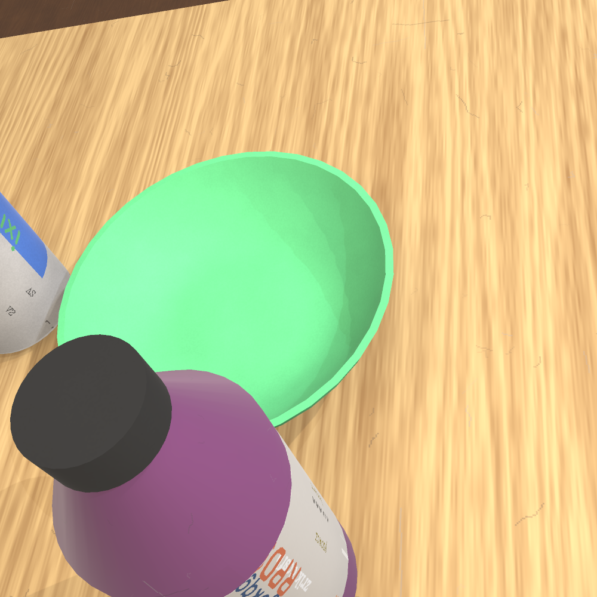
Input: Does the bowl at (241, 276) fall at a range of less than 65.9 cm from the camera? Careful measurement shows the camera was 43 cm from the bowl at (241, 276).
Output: Yes.
